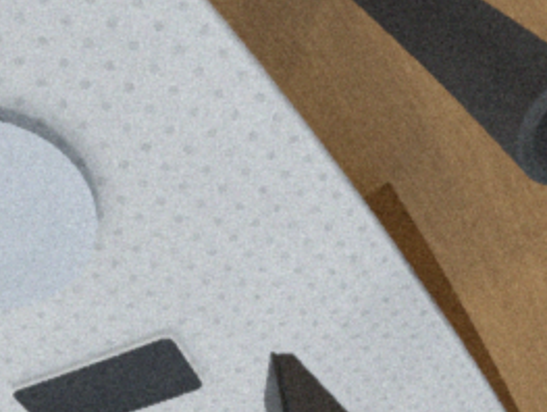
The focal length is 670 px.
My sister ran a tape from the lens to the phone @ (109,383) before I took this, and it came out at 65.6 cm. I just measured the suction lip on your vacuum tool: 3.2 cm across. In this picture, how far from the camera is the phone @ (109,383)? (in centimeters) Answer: That's 65.6 cm.
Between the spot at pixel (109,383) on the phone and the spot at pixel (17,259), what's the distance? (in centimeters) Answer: Straight line: 17.9 cm.
